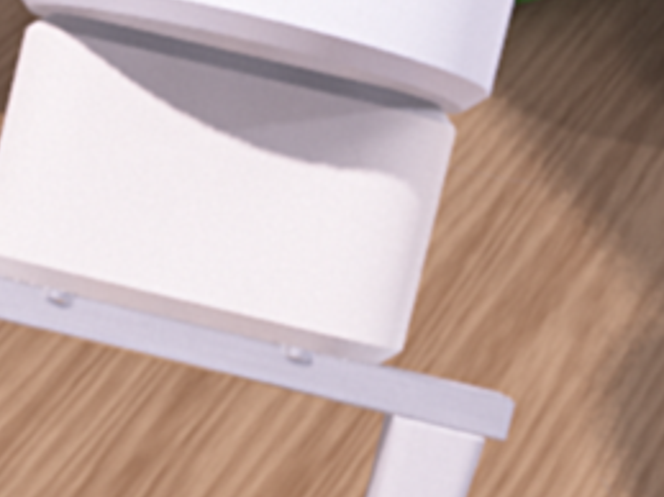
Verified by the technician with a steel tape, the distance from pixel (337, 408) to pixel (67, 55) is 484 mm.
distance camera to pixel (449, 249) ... 992 mm
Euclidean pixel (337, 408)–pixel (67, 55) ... 484 mm
